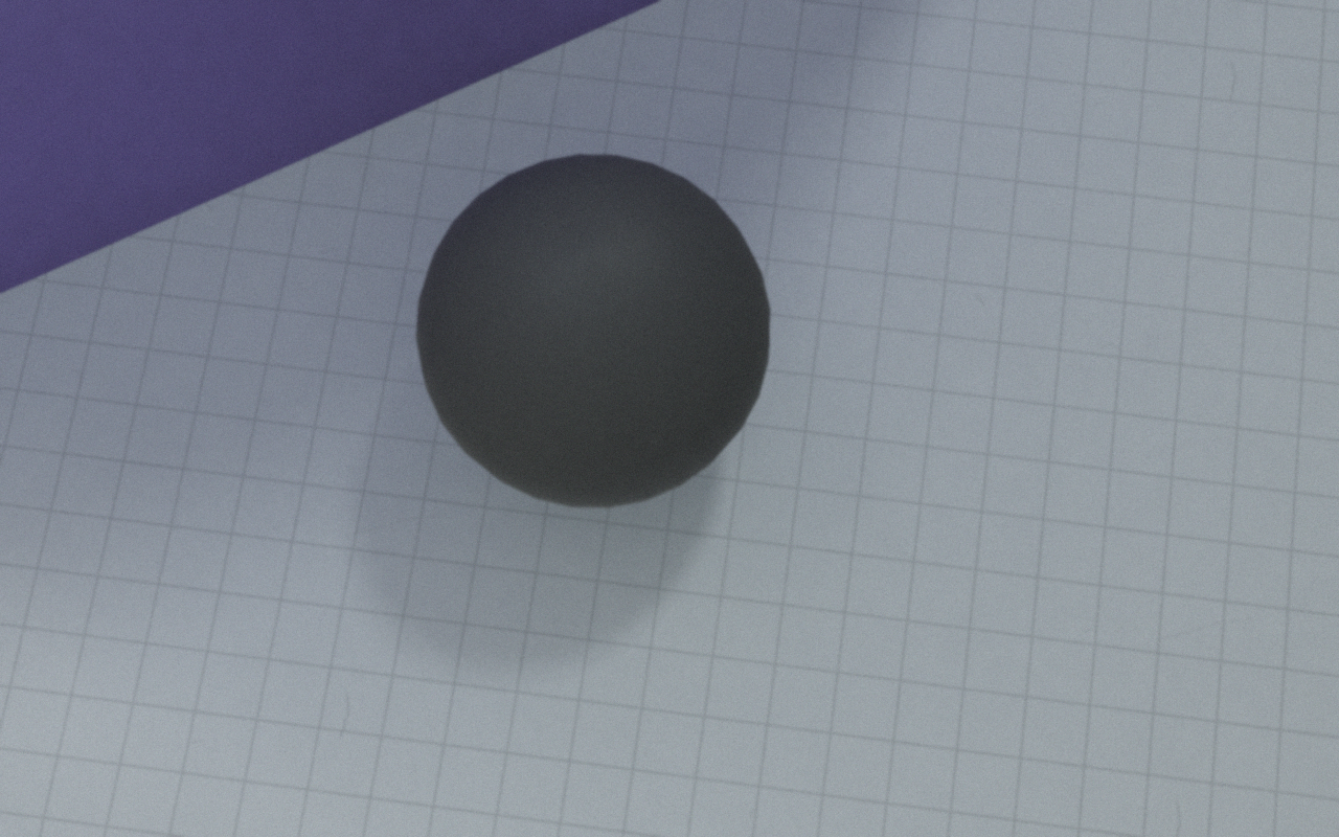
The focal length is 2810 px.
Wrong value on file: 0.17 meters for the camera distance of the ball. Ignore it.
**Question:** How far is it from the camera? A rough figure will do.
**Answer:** The depth of the ball is 0.5 meters.

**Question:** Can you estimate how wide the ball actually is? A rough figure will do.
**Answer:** Edge to edge, the ball spans 0.06 meters.

